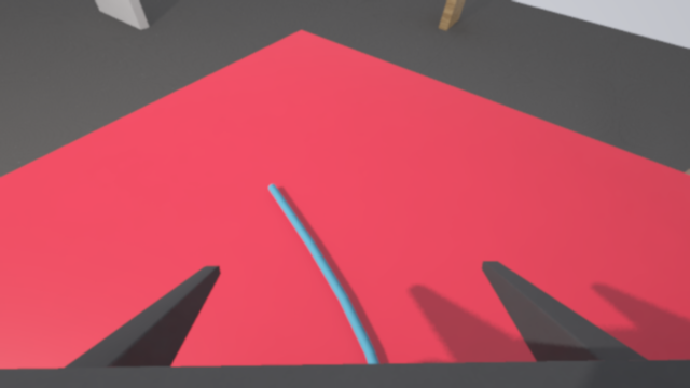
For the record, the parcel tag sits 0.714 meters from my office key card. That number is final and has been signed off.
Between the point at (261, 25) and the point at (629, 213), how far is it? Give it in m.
2.794 meters
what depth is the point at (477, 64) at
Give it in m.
2.371 meters
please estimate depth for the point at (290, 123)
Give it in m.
0.302 meters
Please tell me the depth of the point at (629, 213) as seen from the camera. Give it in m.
0.262 meters
